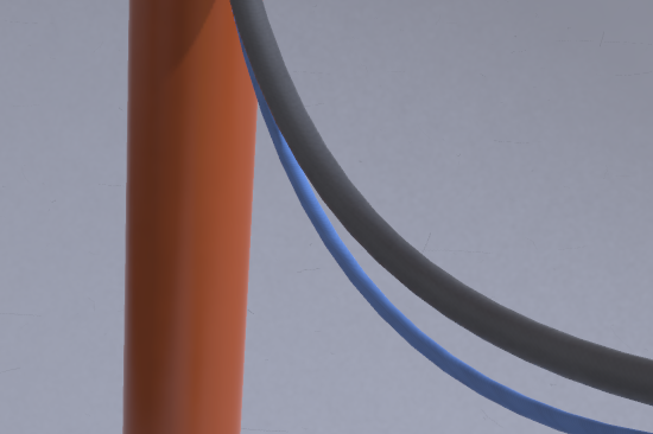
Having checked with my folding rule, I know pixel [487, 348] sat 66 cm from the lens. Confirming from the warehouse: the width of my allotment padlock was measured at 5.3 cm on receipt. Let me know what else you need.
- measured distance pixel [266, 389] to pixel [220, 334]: 22 cm.
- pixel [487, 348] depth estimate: 66 cm.
